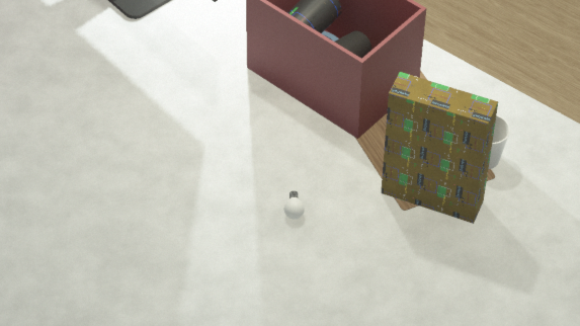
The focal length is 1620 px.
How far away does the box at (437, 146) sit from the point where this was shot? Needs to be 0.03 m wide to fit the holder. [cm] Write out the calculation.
True size ≈ 19.8 cm
Edge pixels: (385, 132), (488, 163)
Size in pixels = sqrt((488 - 385)^2 + (163 - 132)^2) = 108 px
Depth = focal length * true size / size in pixels = 1620 * 19.8 / 108 = 297.0 cm
